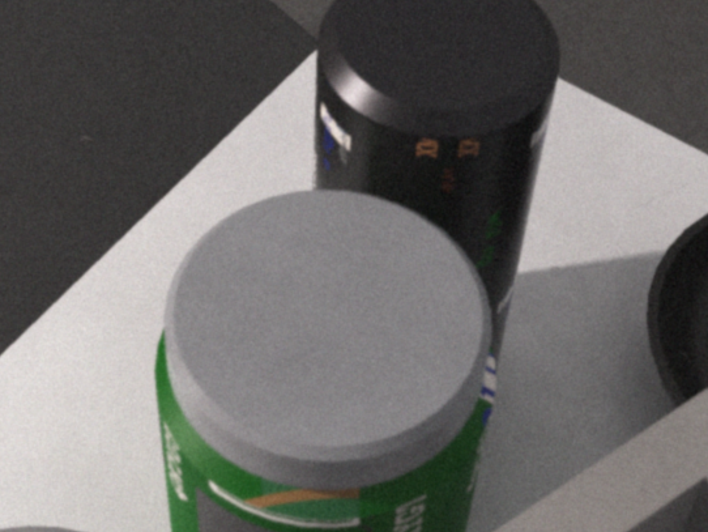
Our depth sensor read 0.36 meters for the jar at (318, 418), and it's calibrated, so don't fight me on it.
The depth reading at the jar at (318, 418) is 0.36 meters.
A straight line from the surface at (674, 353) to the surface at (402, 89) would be 0.18 meters long.
